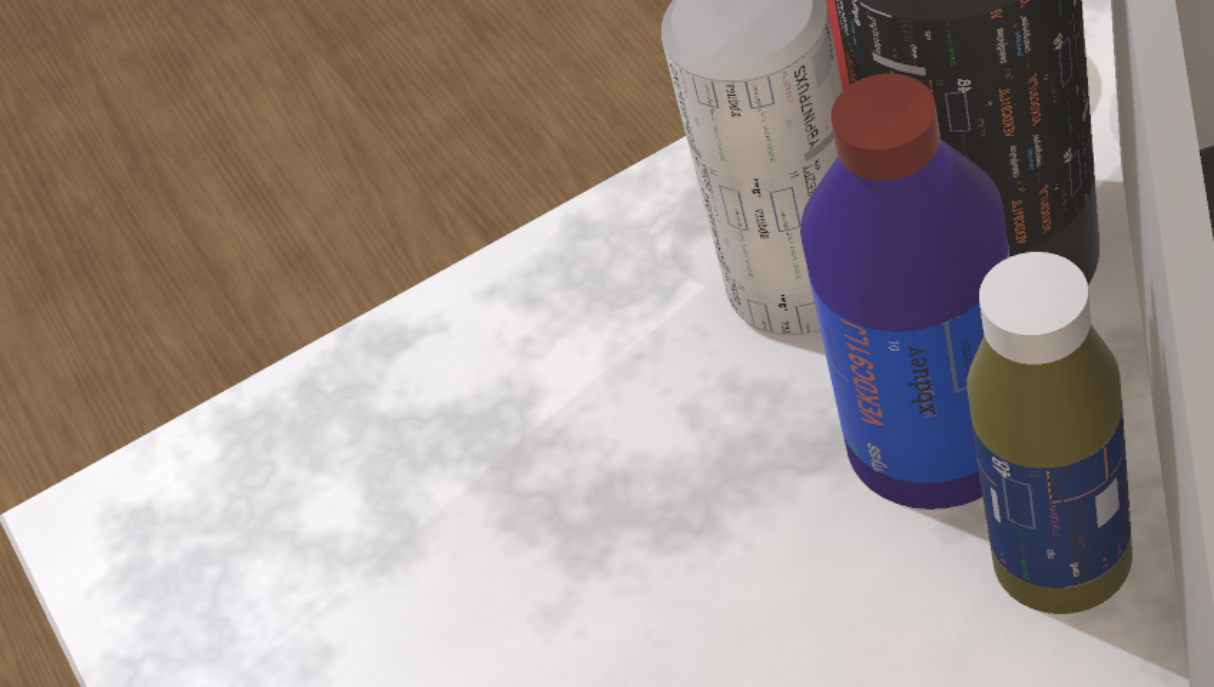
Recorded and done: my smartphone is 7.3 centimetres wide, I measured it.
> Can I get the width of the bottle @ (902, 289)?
~5.3 centimetres
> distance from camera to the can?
~78.3 centimetres
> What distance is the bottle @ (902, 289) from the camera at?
~72.3 centimetres
